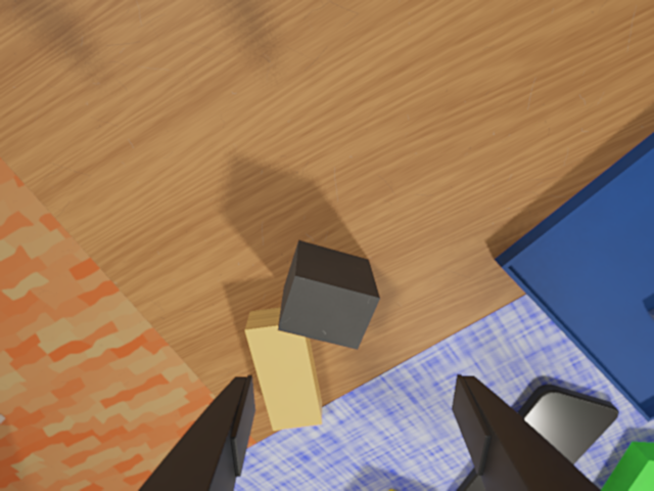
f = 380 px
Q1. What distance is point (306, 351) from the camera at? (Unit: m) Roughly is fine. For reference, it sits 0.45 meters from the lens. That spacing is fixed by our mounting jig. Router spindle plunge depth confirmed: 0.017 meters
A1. 0.45 meters

